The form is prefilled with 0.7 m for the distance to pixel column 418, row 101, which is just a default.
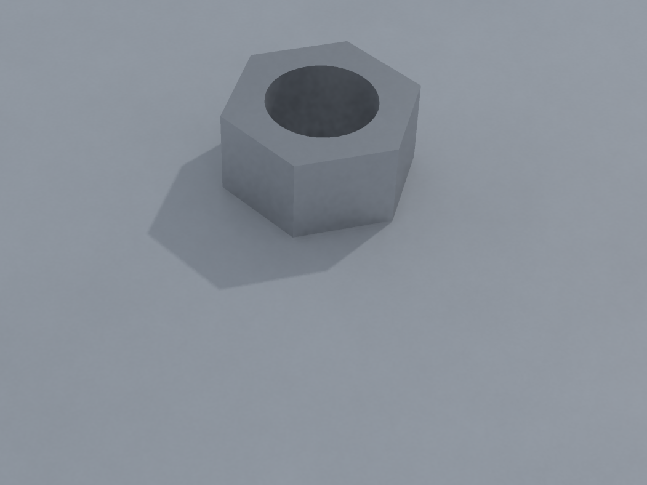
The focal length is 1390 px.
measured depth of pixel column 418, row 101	0.303 m
